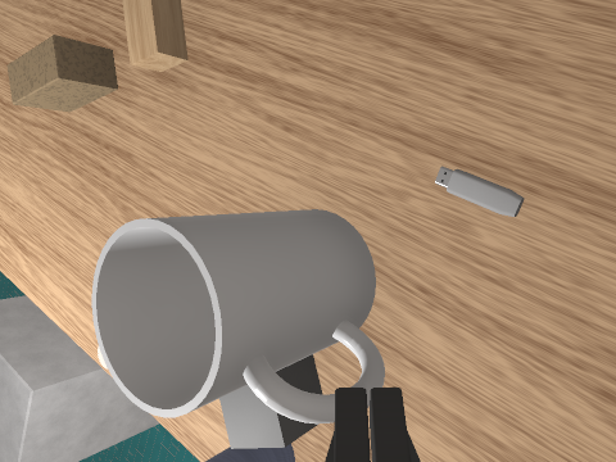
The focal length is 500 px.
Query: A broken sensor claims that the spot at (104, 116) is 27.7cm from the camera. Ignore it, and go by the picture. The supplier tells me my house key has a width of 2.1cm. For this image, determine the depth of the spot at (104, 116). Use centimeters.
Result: 37cm
